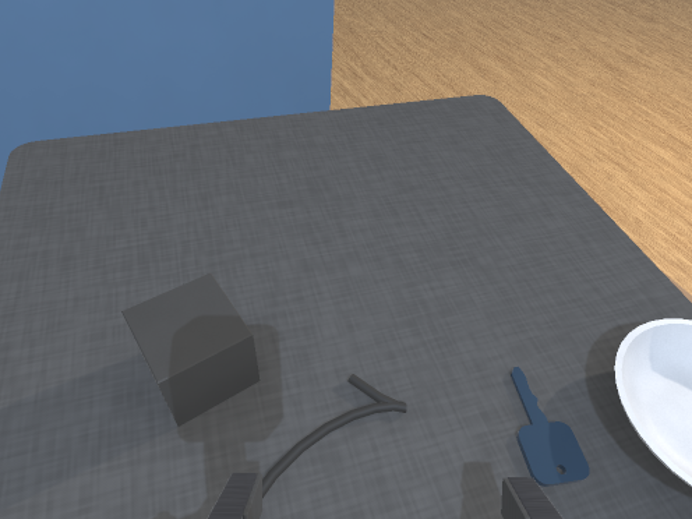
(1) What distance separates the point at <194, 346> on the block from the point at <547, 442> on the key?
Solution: Estimated: 15.2 centimetres.
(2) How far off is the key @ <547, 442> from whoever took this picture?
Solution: 20.3 centimetres from the camera.
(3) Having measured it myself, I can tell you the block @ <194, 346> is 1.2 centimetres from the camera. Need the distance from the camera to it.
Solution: Roughly 18.4 centimetres. The 1.2 centimetres figure must have the wrong number or unit.
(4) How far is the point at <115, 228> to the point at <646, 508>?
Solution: About 29.3 centimetres.
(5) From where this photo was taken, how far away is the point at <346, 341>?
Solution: Roughly 23.5 centimetres from the viewpoint.
